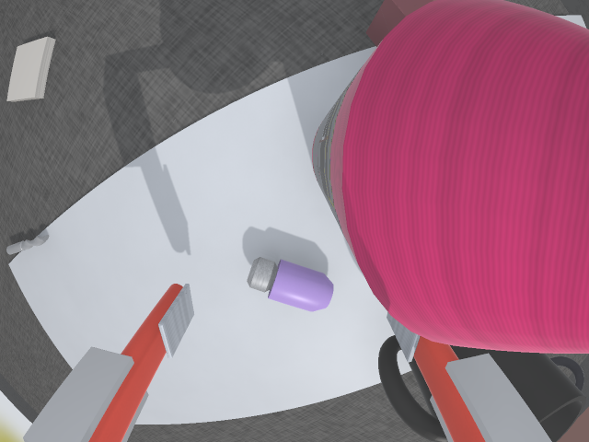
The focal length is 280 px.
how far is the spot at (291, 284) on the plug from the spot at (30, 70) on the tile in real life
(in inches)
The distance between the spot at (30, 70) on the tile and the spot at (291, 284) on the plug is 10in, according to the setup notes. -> 10in
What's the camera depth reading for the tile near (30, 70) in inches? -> approx. 4.8in
